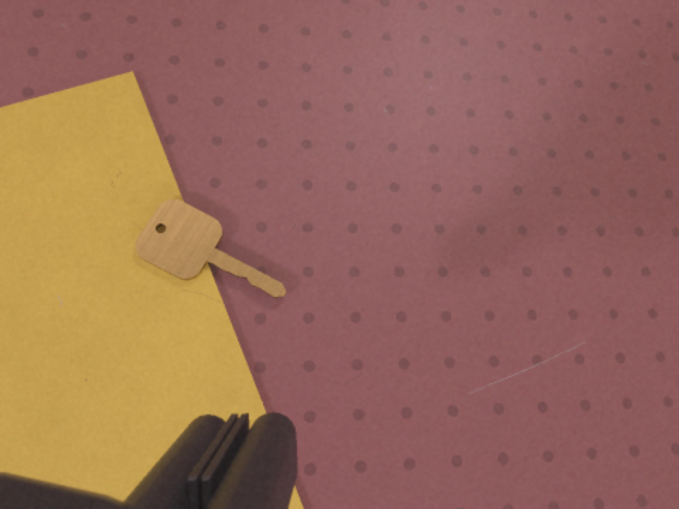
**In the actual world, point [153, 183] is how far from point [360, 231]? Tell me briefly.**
Roughly 8.5 cm in a straight line.

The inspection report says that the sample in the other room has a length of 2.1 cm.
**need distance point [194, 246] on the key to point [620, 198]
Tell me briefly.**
About 18.9 cm apart.

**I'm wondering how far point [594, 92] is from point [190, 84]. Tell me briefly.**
approx 18.9 cm

